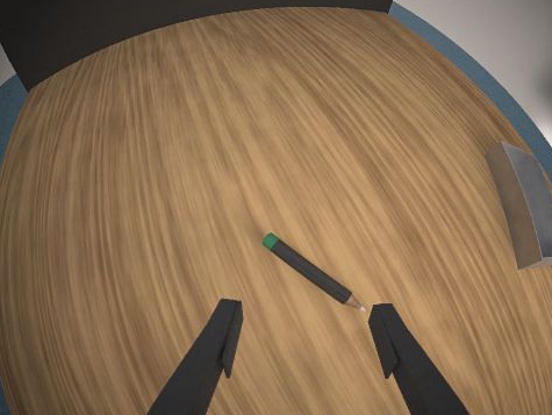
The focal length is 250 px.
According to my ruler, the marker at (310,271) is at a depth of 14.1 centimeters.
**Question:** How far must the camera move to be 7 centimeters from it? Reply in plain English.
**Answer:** That would be 7.1 centimeters.

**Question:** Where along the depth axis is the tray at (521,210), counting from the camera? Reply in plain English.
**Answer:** Depth: 15.7 centimeters.

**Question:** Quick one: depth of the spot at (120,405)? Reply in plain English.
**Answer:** It's 10.2 centimeters away.

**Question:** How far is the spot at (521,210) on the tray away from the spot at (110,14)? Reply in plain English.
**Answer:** It comes to 57.8 centimeters.

